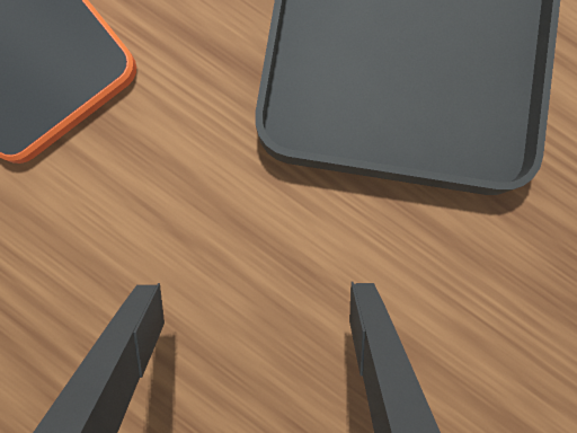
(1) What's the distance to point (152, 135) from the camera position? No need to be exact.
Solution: Around 22 centimeters
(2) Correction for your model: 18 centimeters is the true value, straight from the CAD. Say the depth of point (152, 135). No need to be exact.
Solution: 18 centimeters
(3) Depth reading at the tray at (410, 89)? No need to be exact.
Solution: Around 18 centimeters
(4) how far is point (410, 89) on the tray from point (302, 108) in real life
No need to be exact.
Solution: Around 4 centimeters
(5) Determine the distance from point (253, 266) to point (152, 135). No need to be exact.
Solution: Around 6 centimeters
